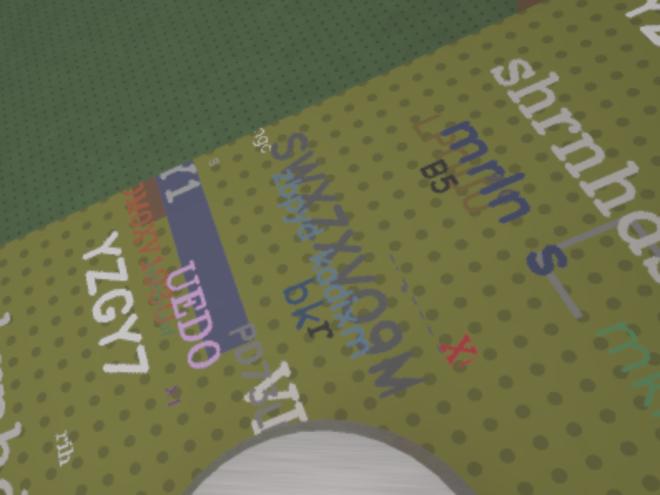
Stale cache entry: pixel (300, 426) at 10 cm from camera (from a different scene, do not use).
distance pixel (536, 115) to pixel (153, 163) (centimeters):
147.2
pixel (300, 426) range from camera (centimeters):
14.8
